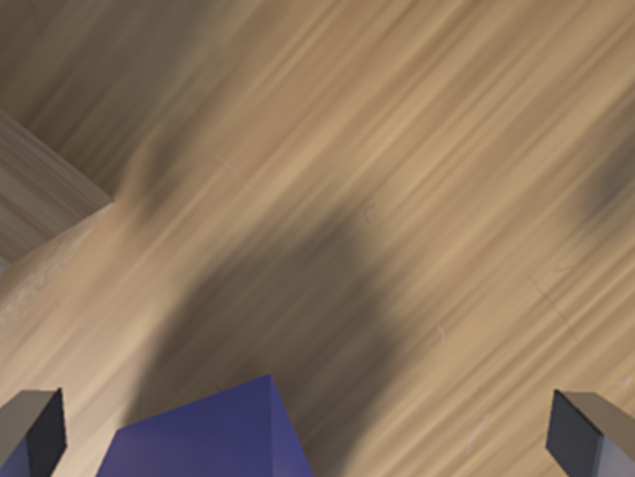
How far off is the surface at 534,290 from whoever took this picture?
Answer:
~5.7 inches.
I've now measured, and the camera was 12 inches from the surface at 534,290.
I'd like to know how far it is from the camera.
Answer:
12 inches.
